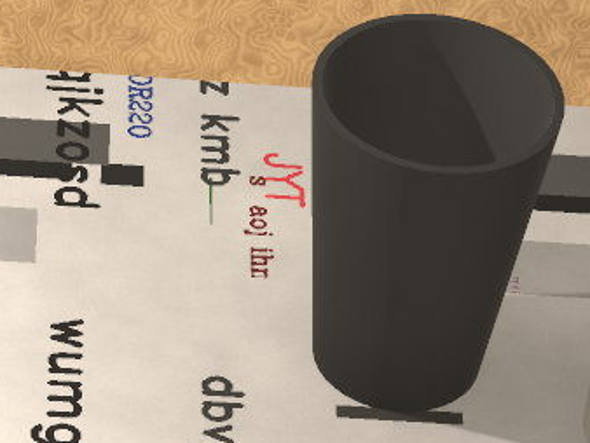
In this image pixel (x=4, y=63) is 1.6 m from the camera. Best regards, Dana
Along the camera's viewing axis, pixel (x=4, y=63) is 1.6 m out.
